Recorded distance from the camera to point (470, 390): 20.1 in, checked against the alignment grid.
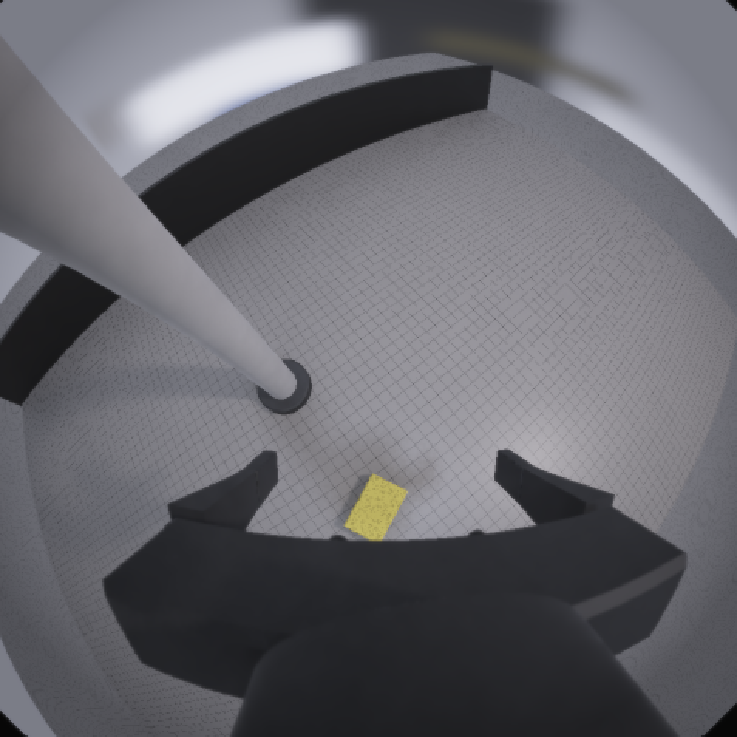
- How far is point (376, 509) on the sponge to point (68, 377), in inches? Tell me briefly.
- 34.4 in
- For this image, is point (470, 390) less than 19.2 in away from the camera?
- no
